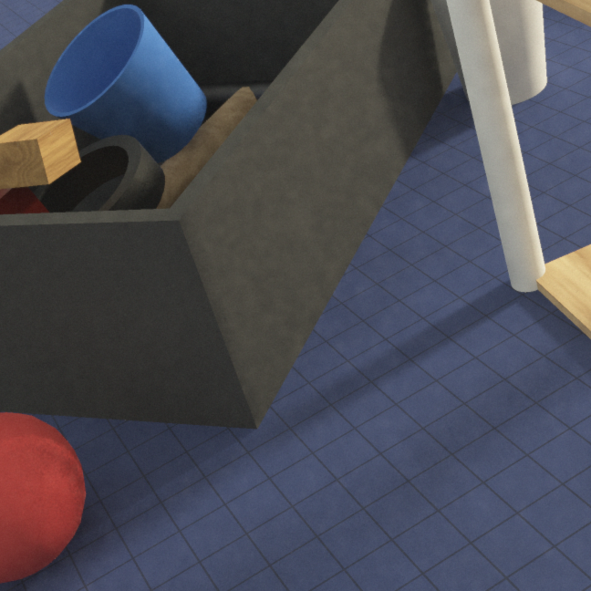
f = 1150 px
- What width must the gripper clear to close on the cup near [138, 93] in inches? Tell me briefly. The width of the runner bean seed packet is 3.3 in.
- Close to 3 in.
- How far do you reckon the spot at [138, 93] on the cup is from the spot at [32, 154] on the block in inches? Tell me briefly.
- About 4.3 in apart.
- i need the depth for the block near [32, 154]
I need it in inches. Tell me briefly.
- I'd say 25.4 in.
